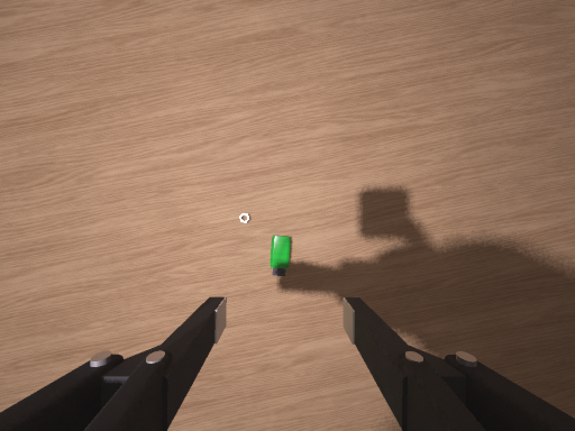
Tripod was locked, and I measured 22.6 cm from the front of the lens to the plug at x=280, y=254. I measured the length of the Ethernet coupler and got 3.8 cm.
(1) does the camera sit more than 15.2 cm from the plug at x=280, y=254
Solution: Yes
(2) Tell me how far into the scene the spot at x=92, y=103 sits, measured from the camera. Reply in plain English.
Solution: The camera is separated from the spot at x=92, y=103 by 22.9 cm.
